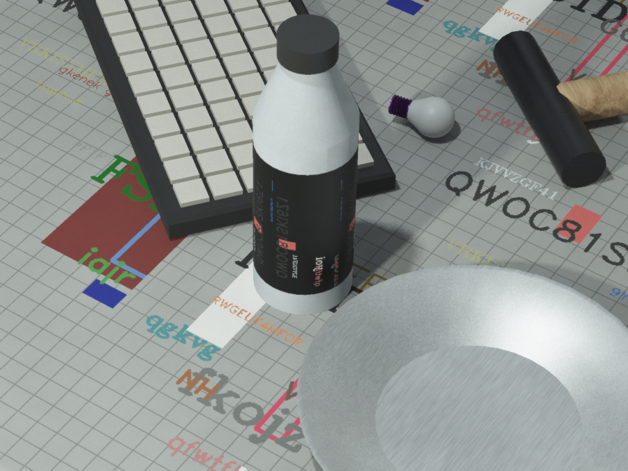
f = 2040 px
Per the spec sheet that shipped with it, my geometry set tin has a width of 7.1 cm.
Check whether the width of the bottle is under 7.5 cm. Yes.
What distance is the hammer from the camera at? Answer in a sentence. The hammer is at a depth of 116.9 cm.
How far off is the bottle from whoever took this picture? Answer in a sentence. The range from the camera to the bottle is 100 cm.
